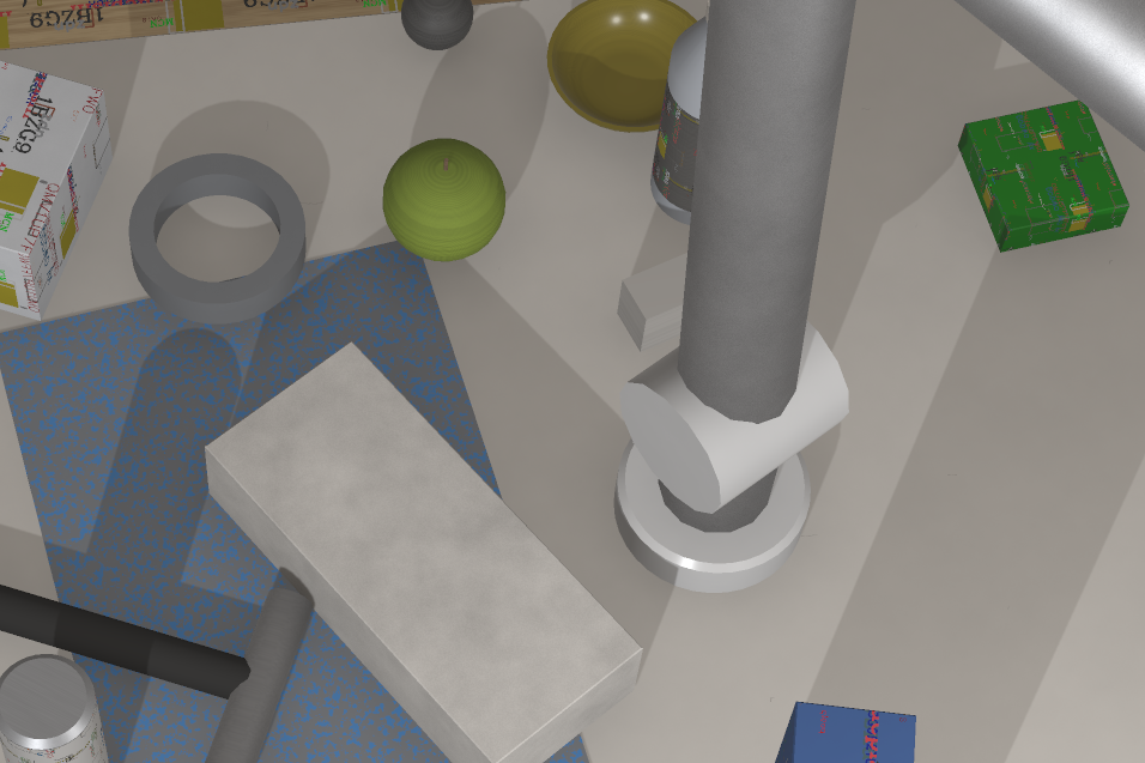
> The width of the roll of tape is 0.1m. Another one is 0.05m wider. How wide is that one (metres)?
0.15m
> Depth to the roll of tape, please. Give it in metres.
1.72m
